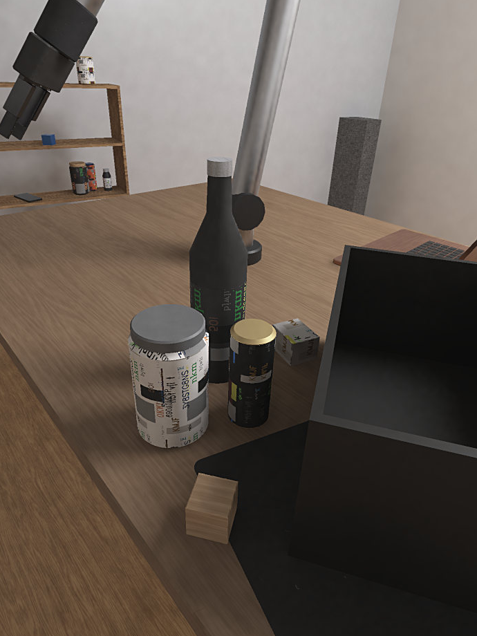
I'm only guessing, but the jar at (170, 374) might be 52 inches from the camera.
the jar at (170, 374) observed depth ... 17.4 inches
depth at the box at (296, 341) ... 24.9 inches
